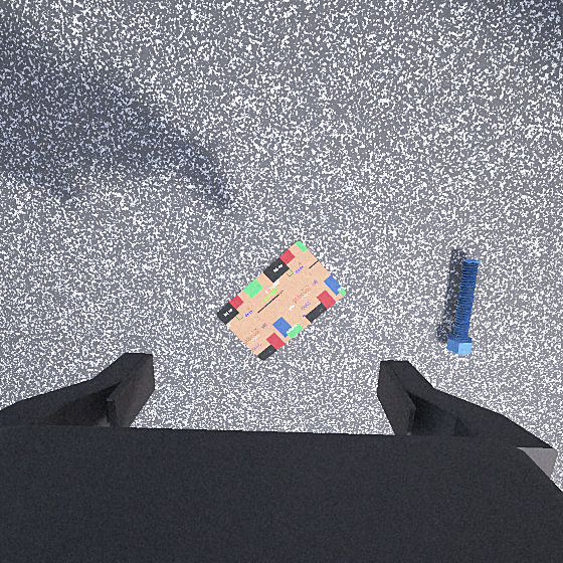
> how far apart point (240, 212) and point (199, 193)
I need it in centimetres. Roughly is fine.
Measured point to point, point (240, 212) and point (199, 193) are 3 cm apart.
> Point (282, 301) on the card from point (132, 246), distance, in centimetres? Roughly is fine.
Measured point to point, point (282, 301) on the card and point (132, 246) are 12 cm apart.
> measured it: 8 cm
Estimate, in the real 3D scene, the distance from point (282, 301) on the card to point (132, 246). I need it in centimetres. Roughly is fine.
The straight-line distance between point (282, 301) on the card and point (132, 246) is 8 cm.
